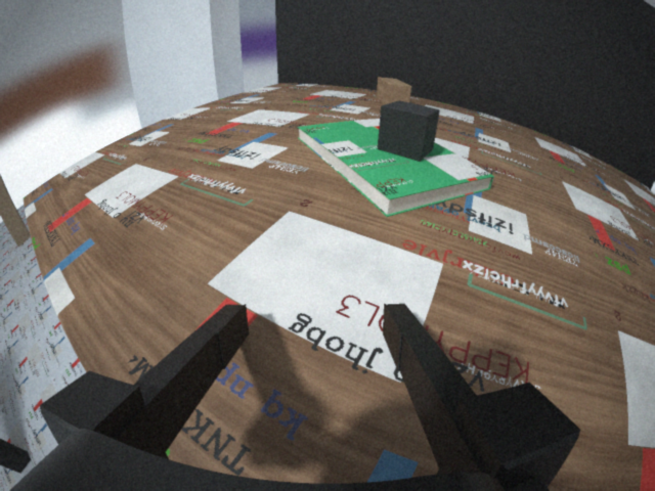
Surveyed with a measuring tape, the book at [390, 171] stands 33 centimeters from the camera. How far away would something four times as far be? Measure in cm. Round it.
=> 132 centimeters
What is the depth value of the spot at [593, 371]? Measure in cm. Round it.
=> 14 centimeters
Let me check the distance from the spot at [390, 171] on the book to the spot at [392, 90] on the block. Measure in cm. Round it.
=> 51 centimeters
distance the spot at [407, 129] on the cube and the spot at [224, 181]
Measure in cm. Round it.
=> 26 centimeters
